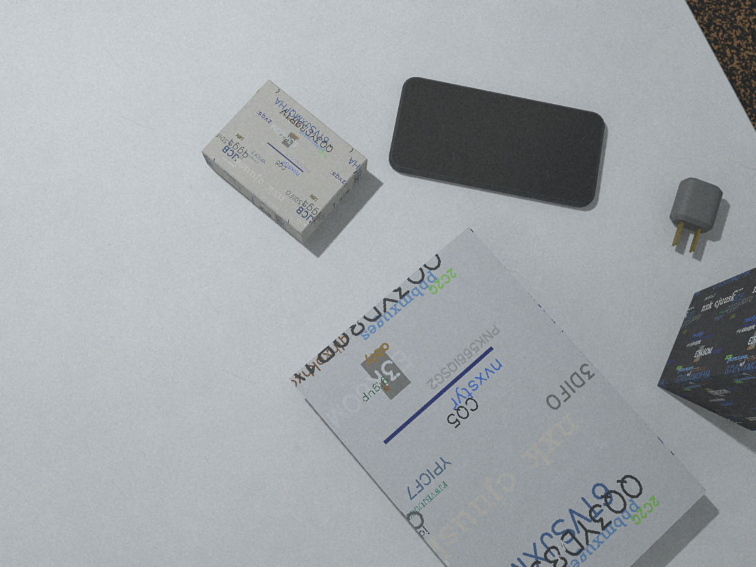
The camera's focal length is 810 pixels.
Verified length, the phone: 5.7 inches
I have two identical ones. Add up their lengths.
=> That comes to 11.4 inches.
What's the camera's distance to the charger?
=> Depth: 21.8 inches.
